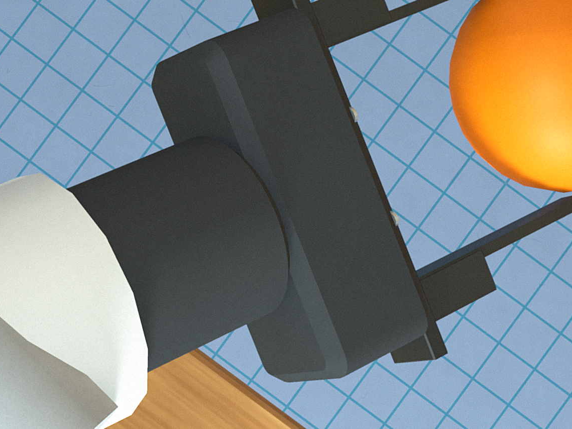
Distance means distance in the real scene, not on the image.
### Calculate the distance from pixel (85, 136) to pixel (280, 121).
46.1 inches

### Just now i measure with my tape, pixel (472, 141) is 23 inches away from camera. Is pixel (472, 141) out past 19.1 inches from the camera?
Yes

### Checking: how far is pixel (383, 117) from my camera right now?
66.8 inches

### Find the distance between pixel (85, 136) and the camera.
66.8 inches

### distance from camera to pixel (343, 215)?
20.3 inches

